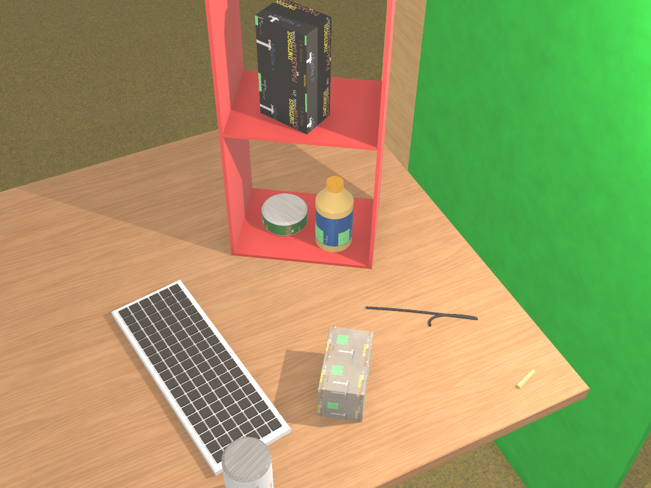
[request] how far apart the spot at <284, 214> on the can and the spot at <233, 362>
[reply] 0.32 m
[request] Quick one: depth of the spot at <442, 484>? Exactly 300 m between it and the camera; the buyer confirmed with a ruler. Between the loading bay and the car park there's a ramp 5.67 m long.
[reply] I think there's been a mix-up: it looks like 2.11 m, not 300 m.
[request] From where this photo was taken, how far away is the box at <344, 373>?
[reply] 1.24 m
